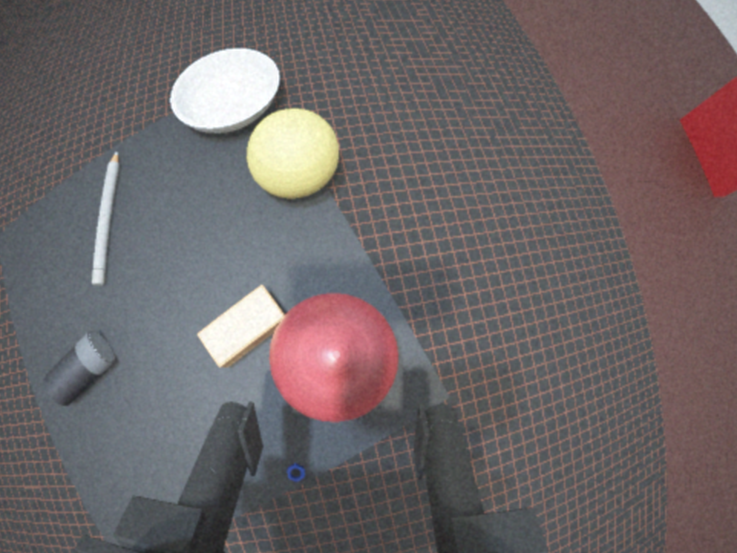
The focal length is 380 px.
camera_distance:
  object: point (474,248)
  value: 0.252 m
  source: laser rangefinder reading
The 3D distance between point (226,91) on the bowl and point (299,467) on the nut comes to 0.276 m.
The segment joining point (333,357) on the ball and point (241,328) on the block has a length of 0.07 m.
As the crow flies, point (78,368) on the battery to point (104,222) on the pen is 0.102 m.
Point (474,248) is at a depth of 0.252 m.
